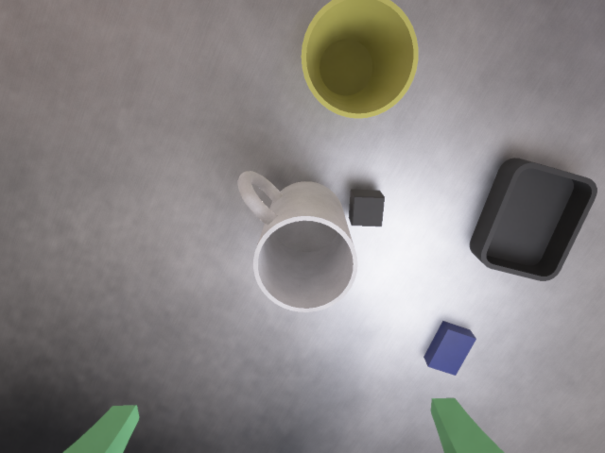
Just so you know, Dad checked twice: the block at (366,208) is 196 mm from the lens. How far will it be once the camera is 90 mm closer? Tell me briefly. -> That comes to 106 mm.
